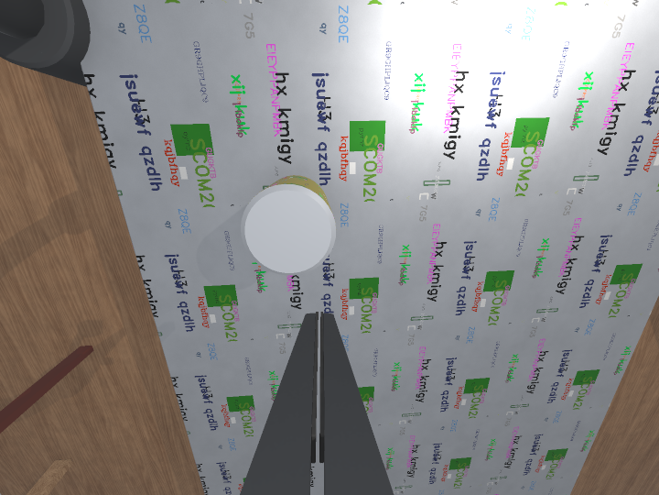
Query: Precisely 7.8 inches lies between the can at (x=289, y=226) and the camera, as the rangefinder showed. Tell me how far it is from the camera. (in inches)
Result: 7.8
